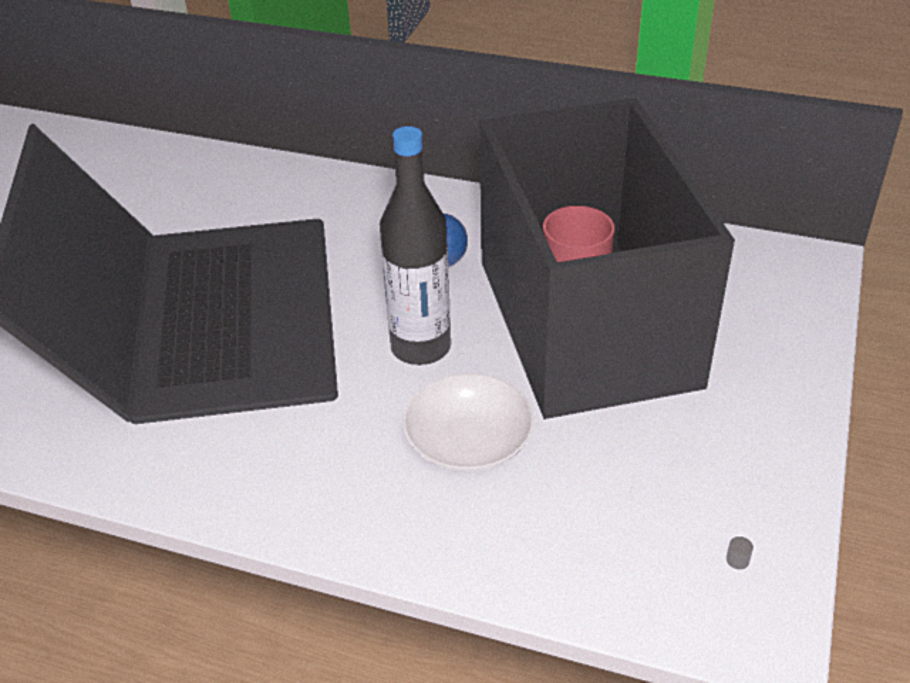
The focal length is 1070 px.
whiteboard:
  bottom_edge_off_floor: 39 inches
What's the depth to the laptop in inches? 54.8
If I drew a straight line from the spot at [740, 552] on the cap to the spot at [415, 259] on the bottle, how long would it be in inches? 18.2
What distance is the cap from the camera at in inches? 41.9
